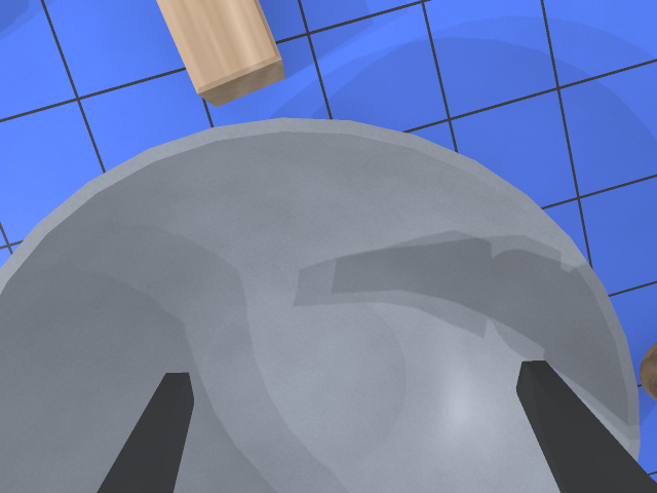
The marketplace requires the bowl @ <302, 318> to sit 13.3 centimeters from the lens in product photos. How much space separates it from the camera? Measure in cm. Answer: Approximately 16.6 centimeters
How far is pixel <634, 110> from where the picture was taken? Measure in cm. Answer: Approximately 16.5 centimeters
